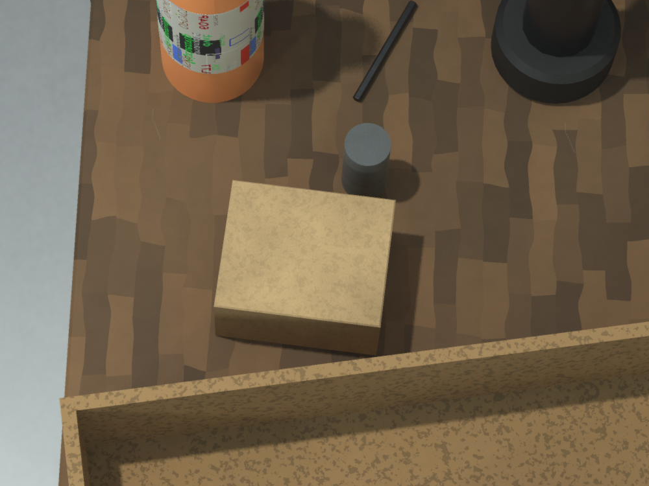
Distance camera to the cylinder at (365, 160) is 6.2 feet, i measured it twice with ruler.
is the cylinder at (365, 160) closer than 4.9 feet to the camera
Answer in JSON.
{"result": false}
